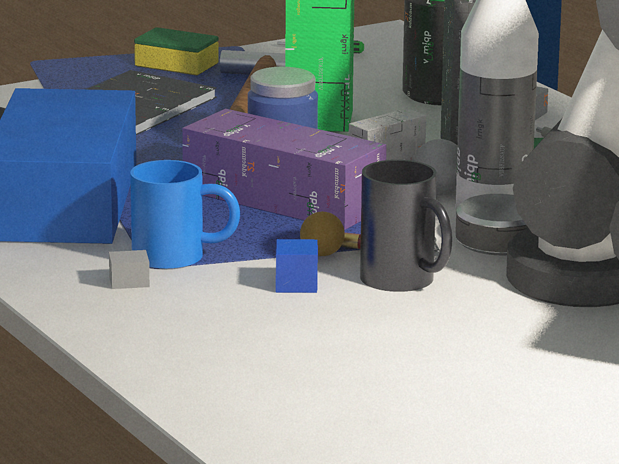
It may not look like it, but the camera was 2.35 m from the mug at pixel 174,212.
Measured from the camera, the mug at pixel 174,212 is 2.35 m away.
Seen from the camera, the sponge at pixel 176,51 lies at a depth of 2.93 m.
